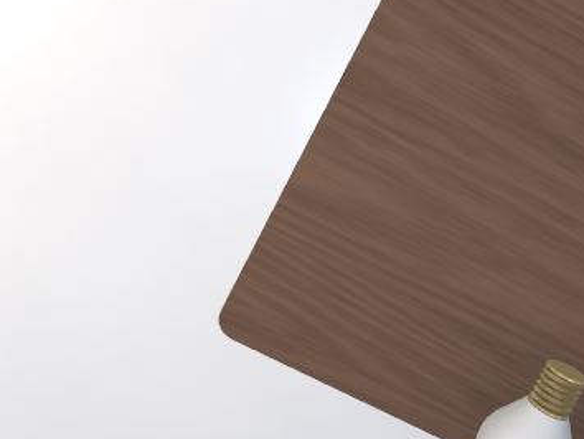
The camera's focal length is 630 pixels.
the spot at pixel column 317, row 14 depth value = 9 inches
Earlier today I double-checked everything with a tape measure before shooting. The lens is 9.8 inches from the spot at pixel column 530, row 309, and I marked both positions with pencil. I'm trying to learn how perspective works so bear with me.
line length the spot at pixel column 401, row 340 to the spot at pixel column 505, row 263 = 2.1 inches
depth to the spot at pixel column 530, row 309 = 9.8 inches
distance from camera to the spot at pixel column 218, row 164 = 9.6 inches
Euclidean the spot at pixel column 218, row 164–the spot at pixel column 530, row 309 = 5.4 inches
